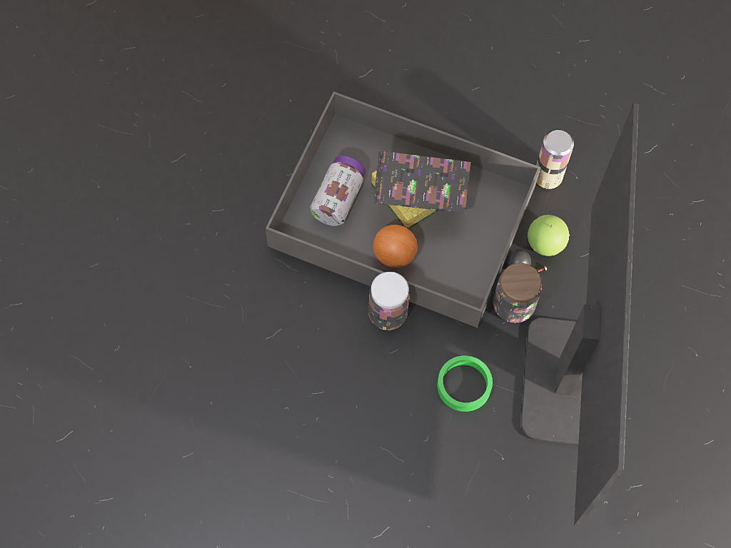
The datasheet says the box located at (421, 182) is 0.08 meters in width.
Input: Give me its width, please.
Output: 0.08 meters
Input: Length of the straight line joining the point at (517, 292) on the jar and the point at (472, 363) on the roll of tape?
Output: 0.13 meters
